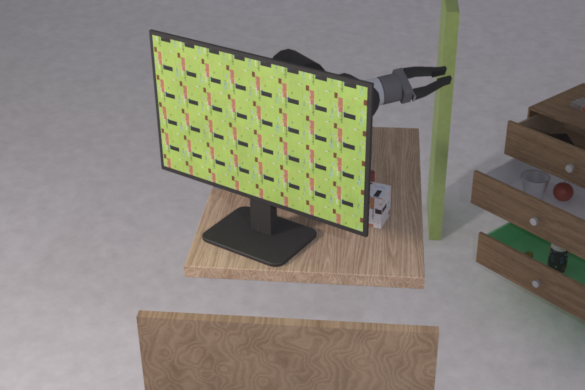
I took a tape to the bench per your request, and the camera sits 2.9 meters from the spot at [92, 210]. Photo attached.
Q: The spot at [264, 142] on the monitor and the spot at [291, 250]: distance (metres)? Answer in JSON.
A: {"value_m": 0.2}
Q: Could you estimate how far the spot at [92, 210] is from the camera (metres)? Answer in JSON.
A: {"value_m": 2.9}
